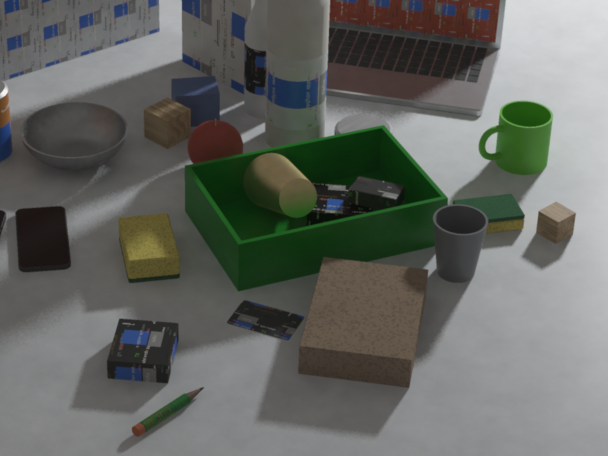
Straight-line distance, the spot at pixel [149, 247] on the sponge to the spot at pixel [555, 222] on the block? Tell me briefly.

Around 1.8 ft.

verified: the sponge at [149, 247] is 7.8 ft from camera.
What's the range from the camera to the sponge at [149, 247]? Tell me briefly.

7.8 ft, as you mentioned.

